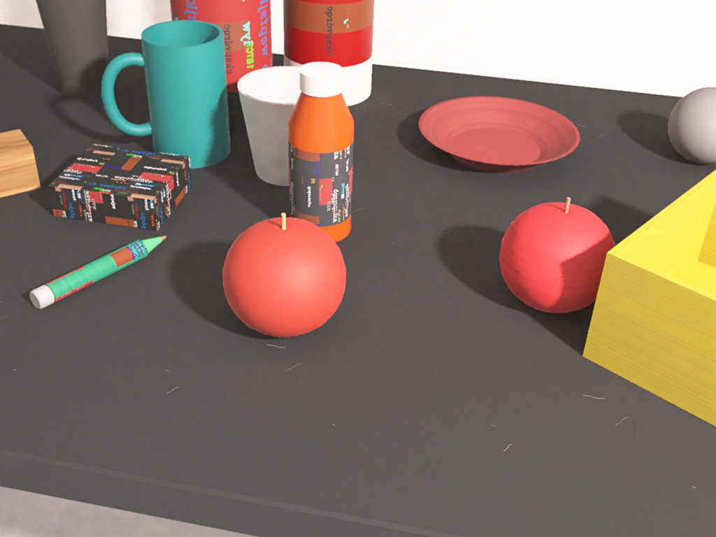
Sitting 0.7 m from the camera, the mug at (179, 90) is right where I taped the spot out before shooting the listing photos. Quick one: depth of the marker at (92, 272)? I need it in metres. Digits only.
0.588
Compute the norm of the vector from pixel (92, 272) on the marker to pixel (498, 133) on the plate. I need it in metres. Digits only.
0.41
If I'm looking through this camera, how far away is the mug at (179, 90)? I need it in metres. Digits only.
0.7
